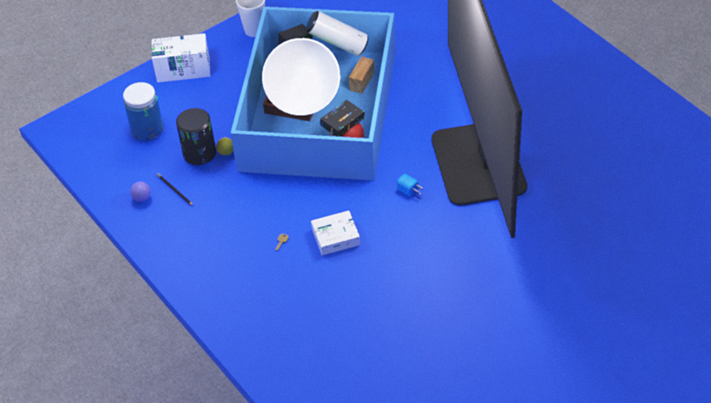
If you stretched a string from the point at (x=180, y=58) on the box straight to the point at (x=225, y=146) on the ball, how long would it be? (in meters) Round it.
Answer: about 0.3 m
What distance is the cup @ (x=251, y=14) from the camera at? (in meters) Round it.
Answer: about 3.2 m
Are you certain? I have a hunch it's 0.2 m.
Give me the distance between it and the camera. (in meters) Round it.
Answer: about 3.2 m
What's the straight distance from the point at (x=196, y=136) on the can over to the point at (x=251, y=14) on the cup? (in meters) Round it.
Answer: about 0.4 m
